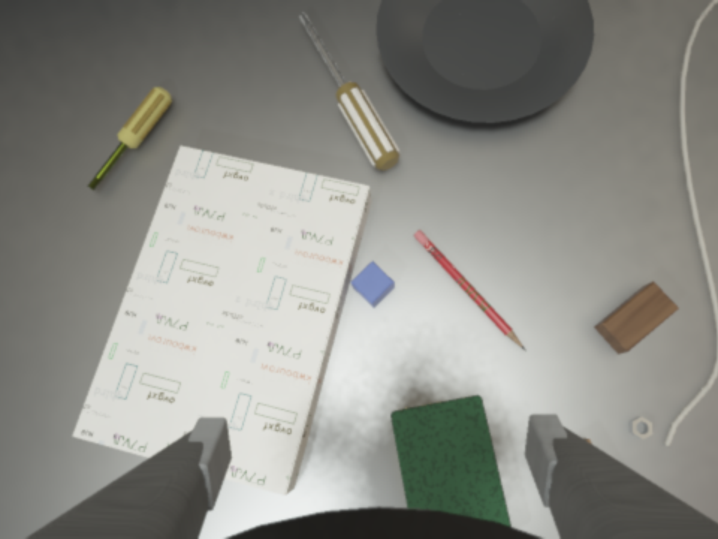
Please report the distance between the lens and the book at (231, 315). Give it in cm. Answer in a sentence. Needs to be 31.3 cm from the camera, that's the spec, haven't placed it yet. The depth of the book at (231, 315) is 36.6 cm.
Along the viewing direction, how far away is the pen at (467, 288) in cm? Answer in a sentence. In camera coordinates, the pen at (467, 288) has a depth of 37.8 cm.
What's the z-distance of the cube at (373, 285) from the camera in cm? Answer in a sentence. Seen from the camera, the cube at (373, 285) lies at a depth of 36.9 cm.
